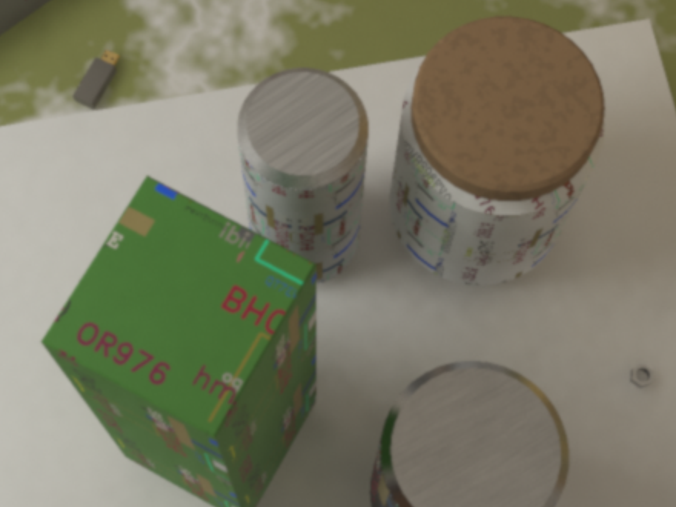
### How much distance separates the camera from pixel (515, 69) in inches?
22.1 in

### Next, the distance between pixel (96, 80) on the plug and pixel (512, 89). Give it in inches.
9.1 in

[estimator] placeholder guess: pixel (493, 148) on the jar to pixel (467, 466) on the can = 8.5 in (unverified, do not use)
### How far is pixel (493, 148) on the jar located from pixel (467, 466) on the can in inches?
5.1 in

